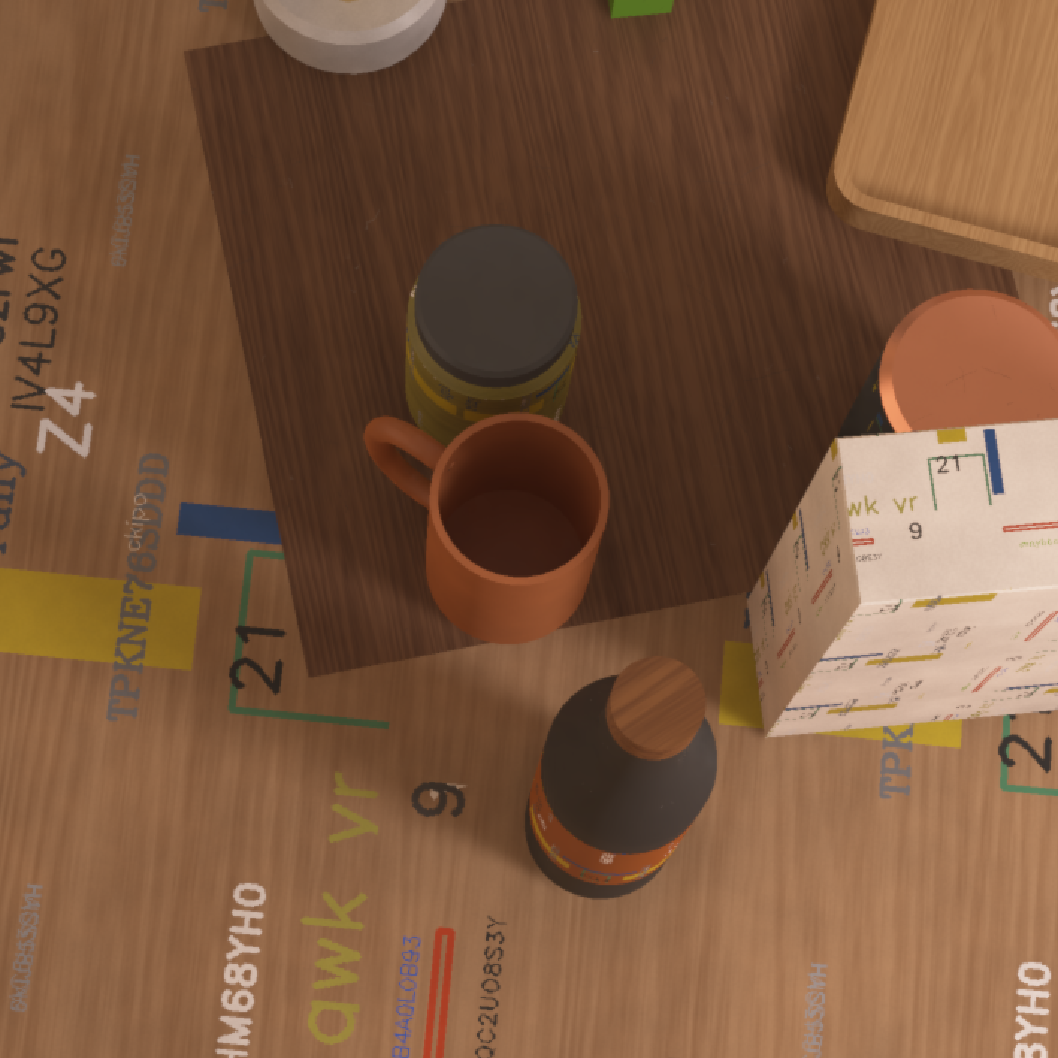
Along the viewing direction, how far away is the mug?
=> About 108.7 cm
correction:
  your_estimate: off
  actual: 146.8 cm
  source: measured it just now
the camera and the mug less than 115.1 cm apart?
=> No
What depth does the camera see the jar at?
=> About 134.7 cm
